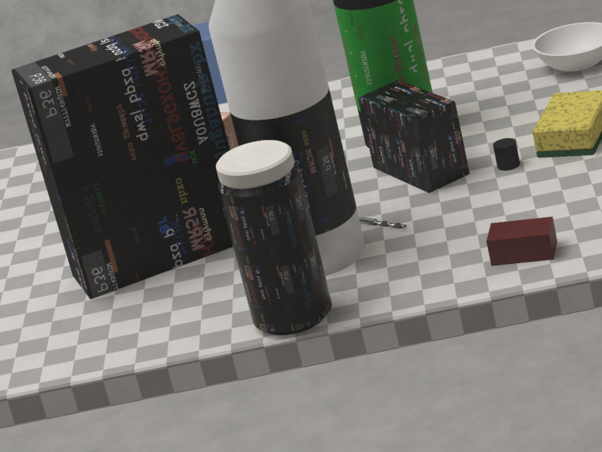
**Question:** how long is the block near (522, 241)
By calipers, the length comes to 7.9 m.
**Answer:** Roughly 0.06 m. The 7.9 m figure must have the wrong number or unit.

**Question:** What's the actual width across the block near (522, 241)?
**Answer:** I'd put it at 0.04 m.

